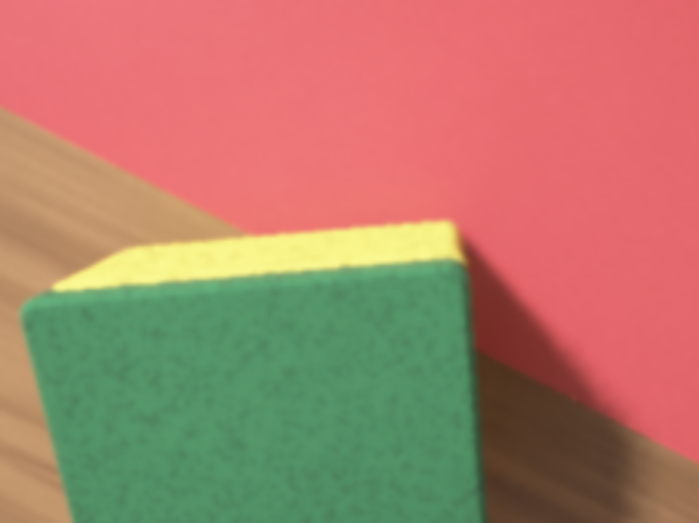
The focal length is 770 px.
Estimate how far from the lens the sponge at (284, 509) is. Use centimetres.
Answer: Approx. 10.1 cm
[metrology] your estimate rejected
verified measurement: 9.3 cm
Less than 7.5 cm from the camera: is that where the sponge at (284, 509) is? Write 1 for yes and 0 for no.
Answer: 0
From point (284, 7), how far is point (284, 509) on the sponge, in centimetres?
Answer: Approx. 6.8 cm
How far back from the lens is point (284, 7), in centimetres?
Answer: Approx. 11.3 cm
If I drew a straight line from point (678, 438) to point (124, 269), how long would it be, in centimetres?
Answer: Approx. 8.9 cm
